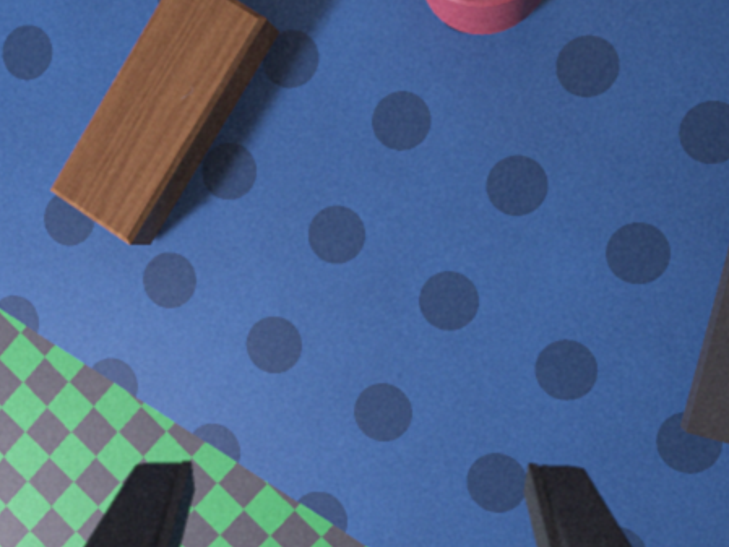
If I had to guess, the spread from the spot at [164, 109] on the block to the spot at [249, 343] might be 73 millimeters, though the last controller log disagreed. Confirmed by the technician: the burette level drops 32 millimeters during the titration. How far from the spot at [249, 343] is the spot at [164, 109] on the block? Approx. 71 millimeters.
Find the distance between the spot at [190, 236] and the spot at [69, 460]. Approx. 80 millimeters.
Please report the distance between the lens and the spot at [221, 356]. Approx. 231 millimeters.
